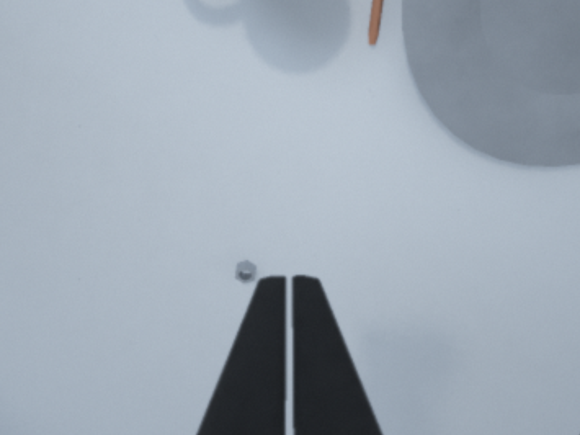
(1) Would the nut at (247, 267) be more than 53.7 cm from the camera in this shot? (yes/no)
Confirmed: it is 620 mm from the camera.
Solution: Yes
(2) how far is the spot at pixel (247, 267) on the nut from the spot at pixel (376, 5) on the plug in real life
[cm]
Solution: 33.5 cm
